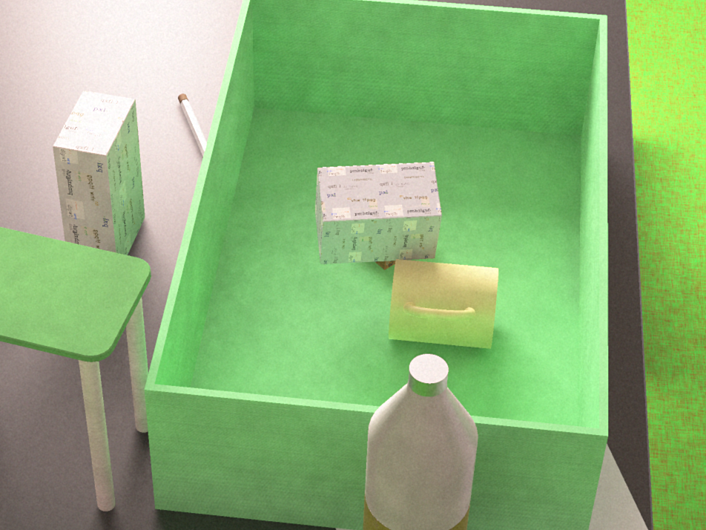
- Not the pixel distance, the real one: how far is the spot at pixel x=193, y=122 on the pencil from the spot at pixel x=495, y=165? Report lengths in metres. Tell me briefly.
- Around 0.35 metres, point to point.
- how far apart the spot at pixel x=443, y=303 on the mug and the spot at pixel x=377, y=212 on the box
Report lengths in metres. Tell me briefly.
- They're about 0.11 metres apart.
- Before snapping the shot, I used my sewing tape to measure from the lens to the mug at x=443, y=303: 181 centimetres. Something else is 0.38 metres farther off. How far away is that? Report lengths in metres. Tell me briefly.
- Going by the figure you gave, it's 2.19 metres.
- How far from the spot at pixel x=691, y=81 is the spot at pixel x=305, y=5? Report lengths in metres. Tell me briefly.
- It comes to 1.97 metres.
